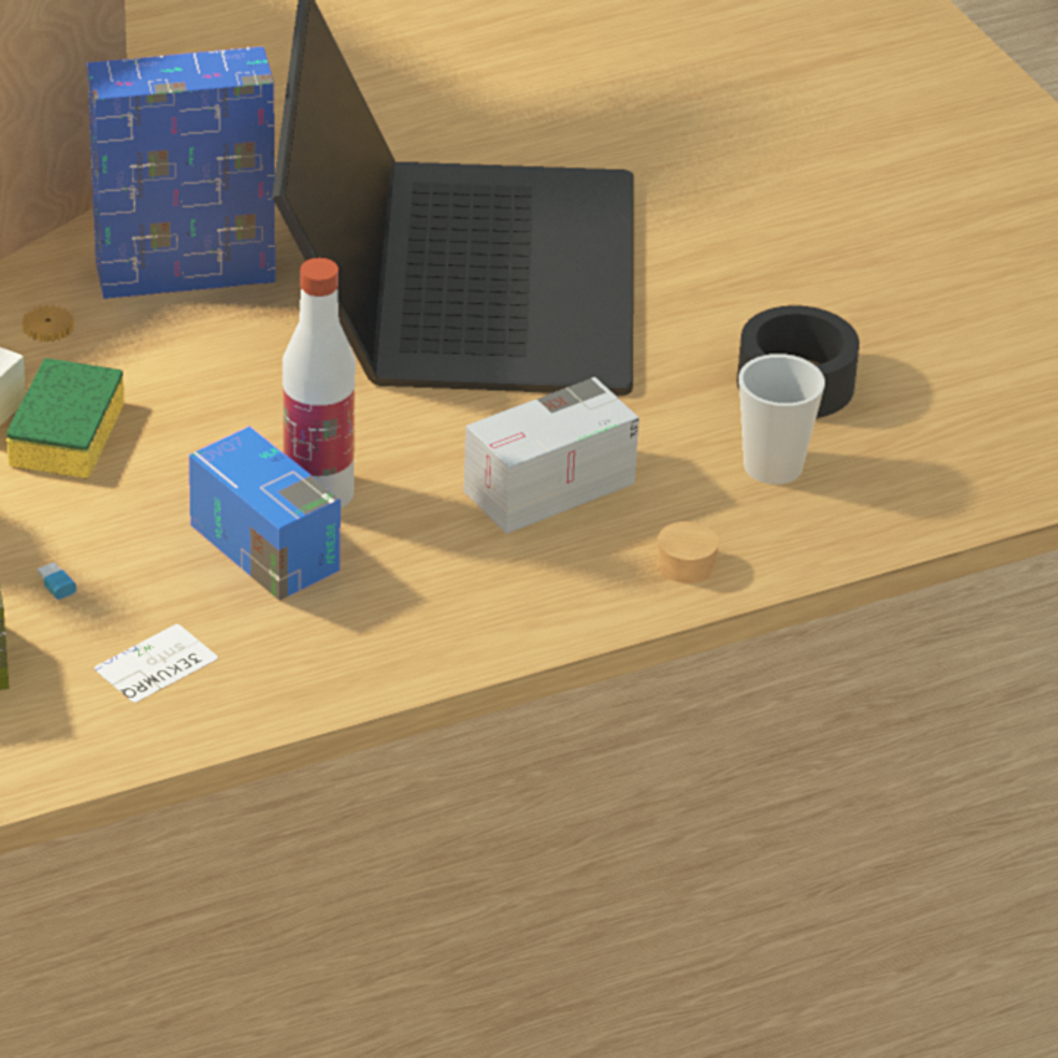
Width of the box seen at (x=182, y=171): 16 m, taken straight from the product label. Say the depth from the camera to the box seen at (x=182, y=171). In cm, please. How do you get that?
16 m can't be right, so I'll go by the picture.
True size ≈ 16.1 cm
Edge pixels: (93, 176), (273, 168)
Size in the image = √((273 − 93)² + (176 − 168)²) = 180 px
Focal length ≈ 3880 px
Distance from the camera = focal length × true size / size in the image = 3880 × 16.1 / 180 = 347.0 cm
